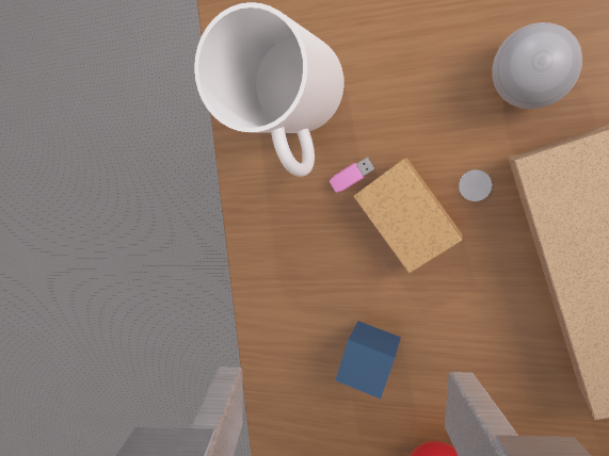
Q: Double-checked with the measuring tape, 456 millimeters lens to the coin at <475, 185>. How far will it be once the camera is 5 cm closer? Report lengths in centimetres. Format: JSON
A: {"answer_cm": 40.6}
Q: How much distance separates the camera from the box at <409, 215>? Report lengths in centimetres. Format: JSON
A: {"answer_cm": 45.2}
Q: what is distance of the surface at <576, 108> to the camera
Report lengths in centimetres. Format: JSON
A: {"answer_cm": 41.7}
